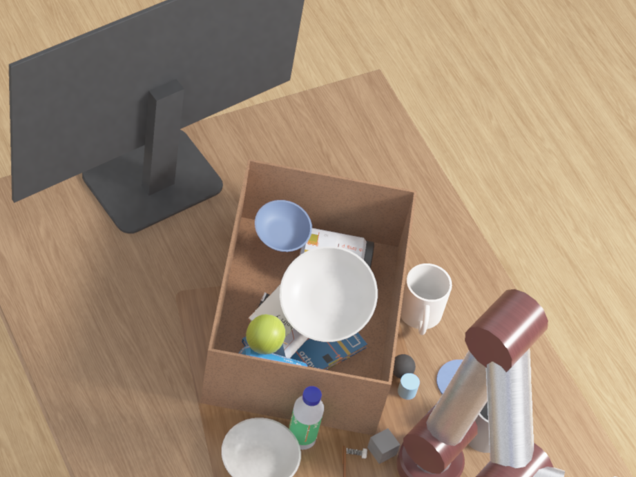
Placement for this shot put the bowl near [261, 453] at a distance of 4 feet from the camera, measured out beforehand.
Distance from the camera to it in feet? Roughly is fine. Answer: 4
